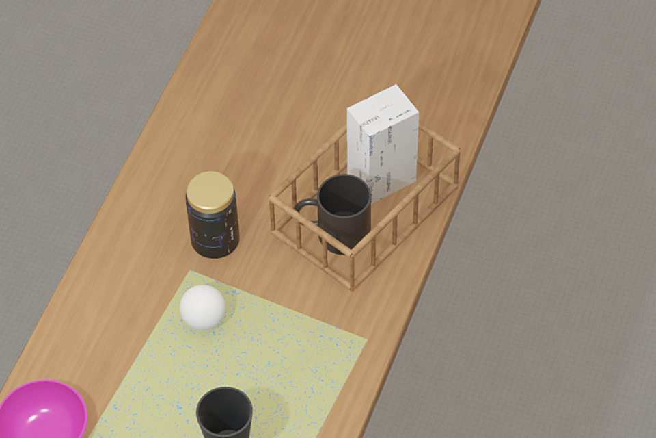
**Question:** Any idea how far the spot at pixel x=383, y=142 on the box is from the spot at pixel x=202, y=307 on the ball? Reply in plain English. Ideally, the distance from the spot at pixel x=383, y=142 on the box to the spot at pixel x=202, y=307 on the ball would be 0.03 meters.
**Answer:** The distance is about 0.36 meters.

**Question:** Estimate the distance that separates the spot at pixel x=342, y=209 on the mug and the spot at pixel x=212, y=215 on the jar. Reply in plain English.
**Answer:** They're about 0.23 meters apart.

